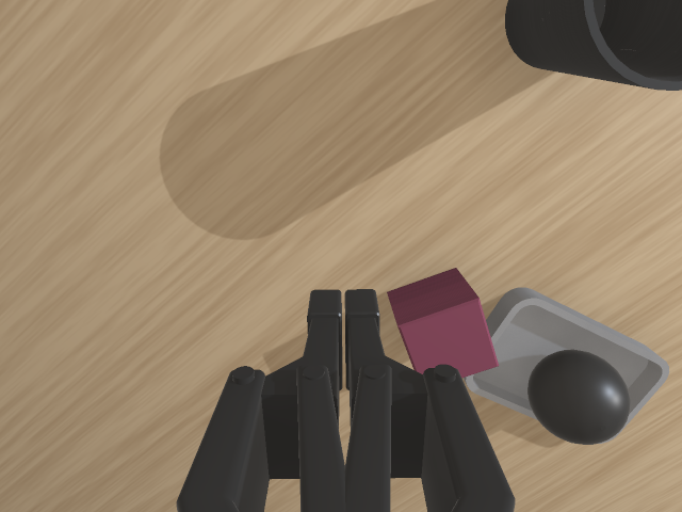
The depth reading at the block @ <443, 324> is 23.8 centimetres.
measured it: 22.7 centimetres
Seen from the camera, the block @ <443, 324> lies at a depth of 22.7 centimetres.
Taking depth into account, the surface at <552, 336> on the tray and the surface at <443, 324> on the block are 9.9 centimetres apart.
